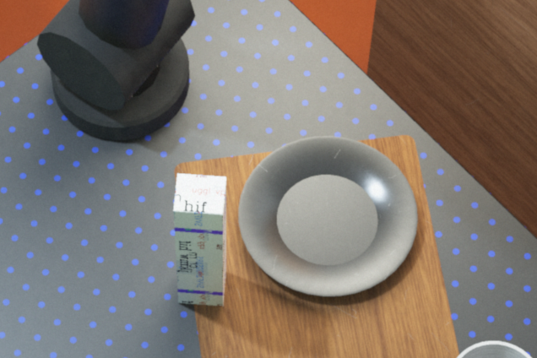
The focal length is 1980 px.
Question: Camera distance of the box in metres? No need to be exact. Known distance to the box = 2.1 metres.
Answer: The answer is 2.1 metres.

